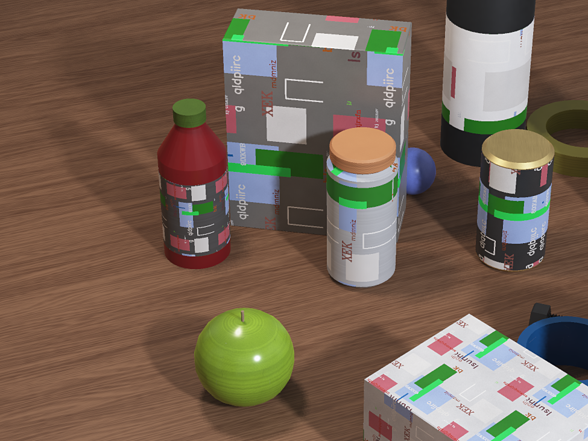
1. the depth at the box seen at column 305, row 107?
approx. 1.45 metres
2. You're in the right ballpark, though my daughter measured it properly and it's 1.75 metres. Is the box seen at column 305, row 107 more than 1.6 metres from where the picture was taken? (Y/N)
Y
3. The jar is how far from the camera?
approx. 1.69 metres
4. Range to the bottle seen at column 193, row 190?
approx. 1.73 metres
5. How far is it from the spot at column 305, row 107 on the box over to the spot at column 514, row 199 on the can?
approx. 0.25 metres
